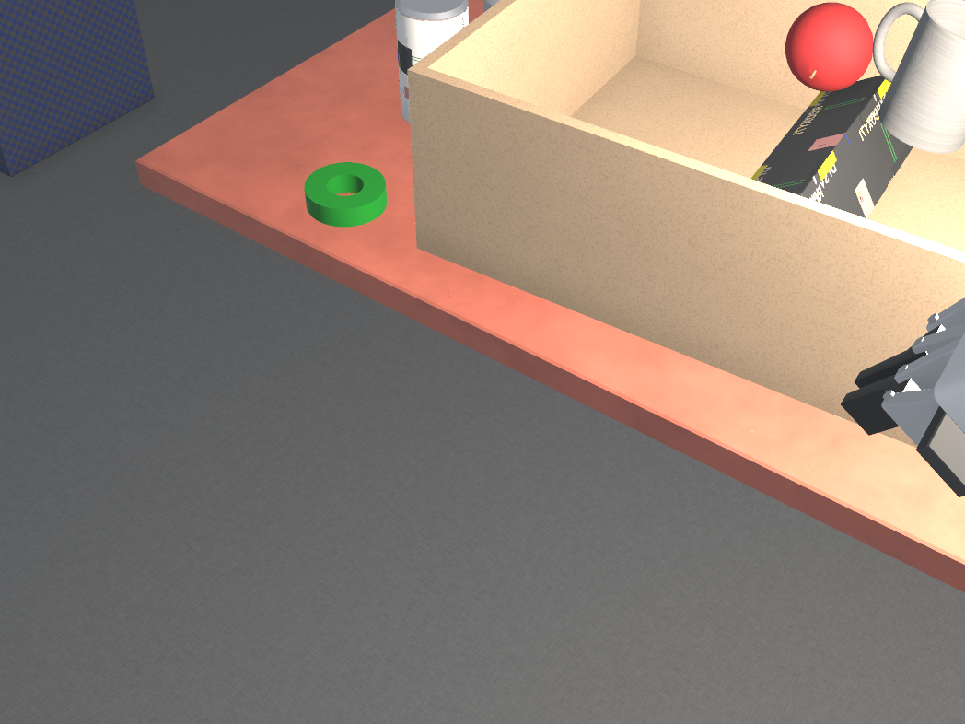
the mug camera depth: 99.8 centimetres
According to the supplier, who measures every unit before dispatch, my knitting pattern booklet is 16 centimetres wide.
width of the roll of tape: 6.9 centimetres
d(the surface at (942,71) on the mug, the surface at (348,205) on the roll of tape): 50.5 centimetres
